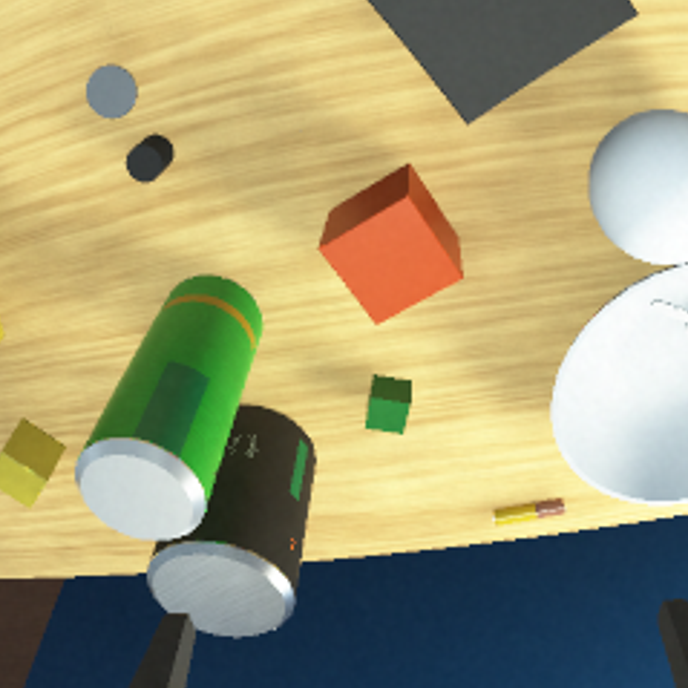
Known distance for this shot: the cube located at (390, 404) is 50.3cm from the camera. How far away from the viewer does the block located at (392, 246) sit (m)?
Around 0.402 m.

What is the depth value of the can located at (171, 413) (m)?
Around 0.362 m.

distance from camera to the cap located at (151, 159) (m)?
Around 0.423 m.

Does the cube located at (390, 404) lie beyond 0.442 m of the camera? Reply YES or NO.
YES.

